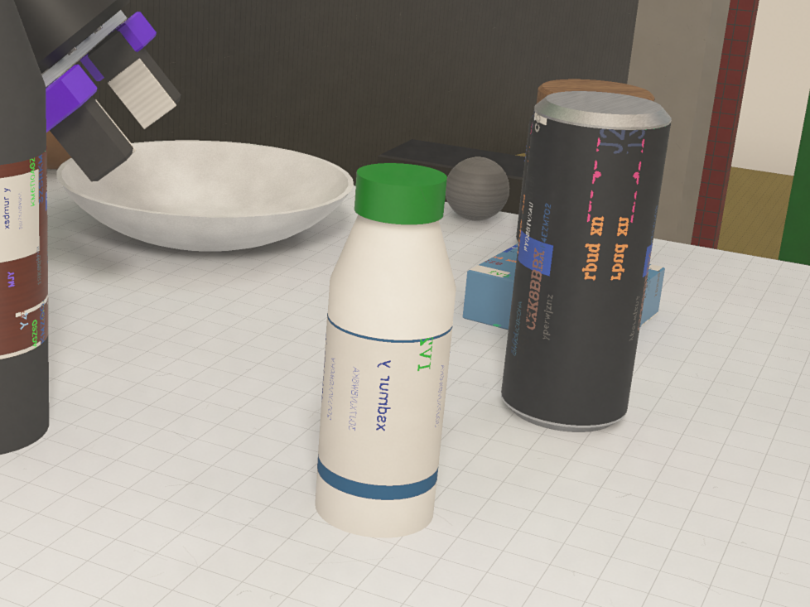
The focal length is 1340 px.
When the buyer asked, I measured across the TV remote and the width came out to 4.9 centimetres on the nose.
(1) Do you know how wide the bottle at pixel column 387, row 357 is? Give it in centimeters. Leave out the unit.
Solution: 4.2
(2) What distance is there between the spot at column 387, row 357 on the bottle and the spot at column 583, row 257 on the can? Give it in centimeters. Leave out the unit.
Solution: 12.5
